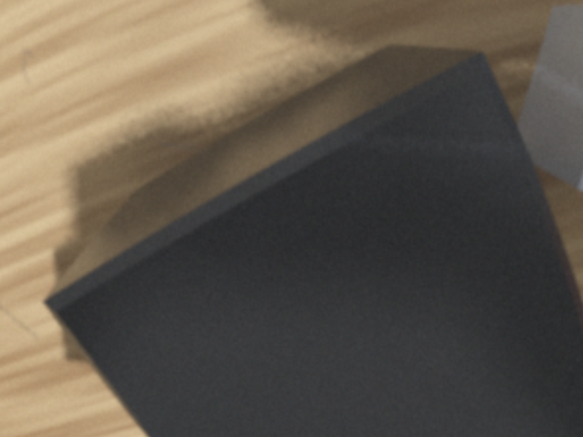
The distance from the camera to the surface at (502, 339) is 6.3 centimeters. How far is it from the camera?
From what you told me, 6.3 centimeters.
